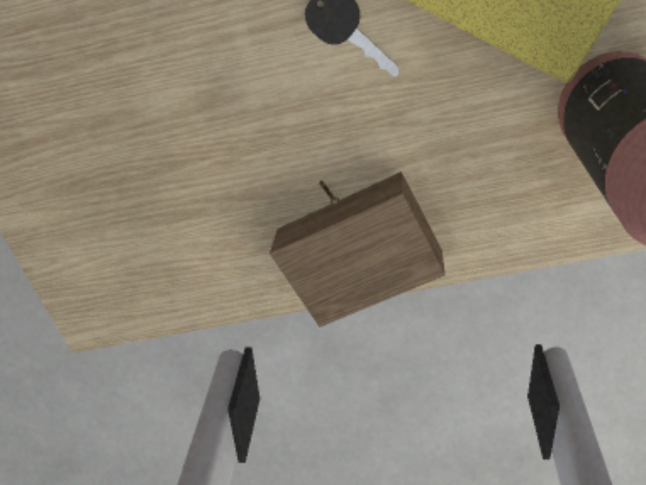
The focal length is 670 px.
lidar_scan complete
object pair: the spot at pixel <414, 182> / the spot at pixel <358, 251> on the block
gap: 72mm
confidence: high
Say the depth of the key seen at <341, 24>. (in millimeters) 471
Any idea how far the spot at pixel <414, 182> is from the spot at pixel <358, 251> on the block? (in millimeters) 72
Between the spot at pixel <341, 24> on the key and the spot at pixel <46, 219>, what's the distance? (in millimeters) 288
